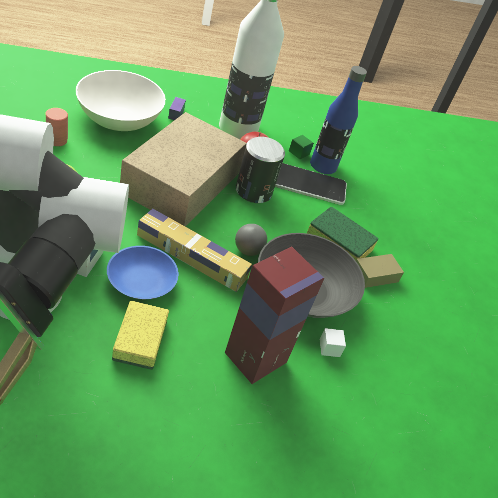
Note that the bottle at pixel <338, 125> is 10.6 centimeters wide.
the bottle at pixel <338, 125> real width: 10.6 centimeters
